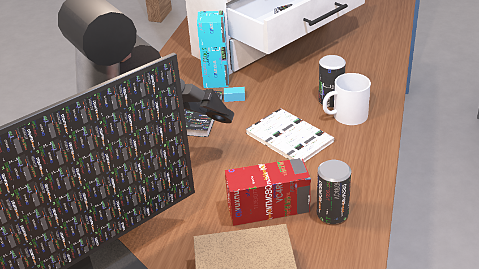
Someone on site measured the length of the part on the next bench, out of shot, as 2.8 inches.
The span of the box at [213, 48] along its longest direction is 8.1 inches.
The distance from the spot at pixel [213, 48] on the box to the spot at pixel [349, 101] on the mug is 15.1 inches.
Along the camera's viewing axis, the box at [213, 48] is 63.5 inches out.
